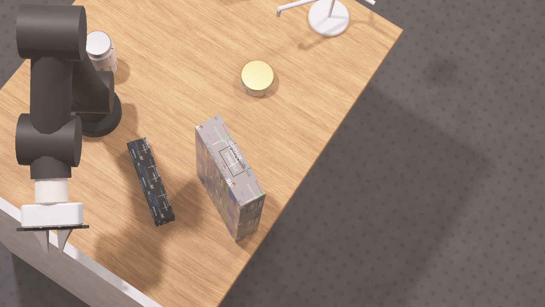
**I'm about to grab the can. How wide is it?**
8 centimetres

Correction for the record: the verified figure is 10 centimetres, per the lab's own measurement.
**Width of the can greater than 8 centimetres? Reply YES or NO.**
YES

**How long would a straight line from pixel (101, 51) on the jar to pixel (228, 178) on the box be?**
59 centimetres

